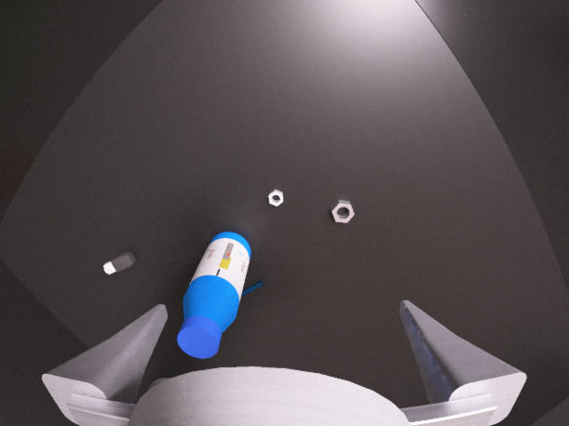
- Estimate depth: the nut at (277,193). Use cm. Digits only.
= 32.7
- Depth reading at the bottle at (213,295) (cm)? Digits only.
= 25.3
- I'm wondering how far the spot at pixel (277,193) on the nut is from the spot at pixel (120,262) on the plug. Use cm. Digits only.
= 19.3
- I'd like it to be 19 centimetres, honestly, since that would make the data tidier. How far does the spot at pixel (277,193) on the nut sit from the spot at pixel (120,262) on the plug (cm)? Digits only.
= 19.3
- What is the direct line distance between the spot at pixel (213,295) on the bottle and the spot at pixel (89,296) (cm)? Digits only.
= 24.4
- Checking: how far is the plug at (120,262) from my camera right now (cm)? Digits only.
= 35.6
